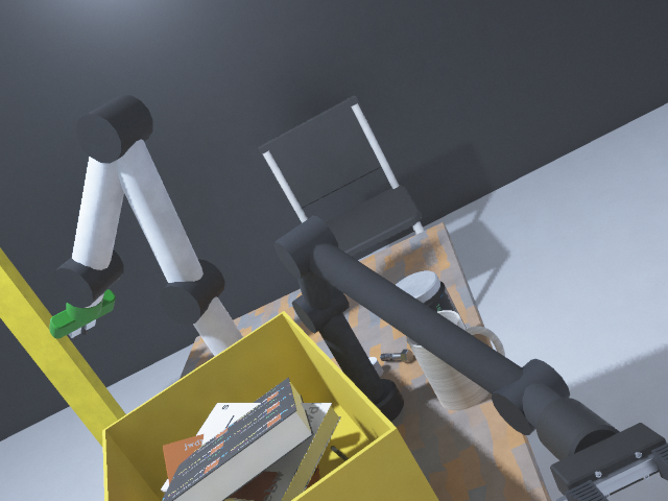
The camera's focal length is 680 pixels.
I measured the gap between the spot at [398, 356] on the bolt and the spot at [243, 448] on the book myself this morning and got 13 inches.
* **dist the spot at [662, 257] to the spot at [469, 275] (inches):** 22.5
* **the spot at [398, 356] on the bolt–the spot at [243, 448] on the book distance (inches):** 13
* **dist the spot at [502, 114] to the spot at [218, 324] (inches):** 72.1
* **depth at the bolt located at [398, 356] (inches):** 31.2
